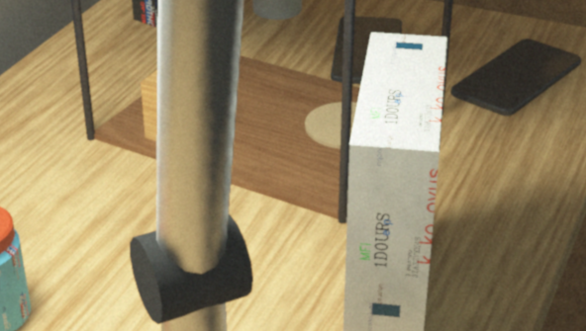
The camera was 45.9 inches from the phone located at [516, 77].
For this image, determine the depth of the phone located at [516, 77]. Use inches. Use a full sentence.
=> The distance from the camera to the phone located at [516, 77] is 45.9 inches.
